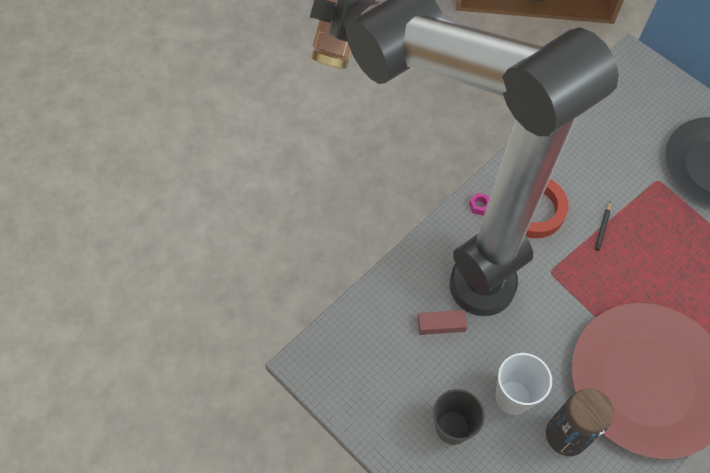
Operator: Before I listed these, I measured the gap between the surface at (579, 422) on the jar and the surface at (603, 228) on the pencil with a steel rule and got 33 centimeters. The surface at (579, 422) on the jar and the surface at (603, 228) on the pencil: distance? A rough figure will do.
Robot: 33 centimeters.
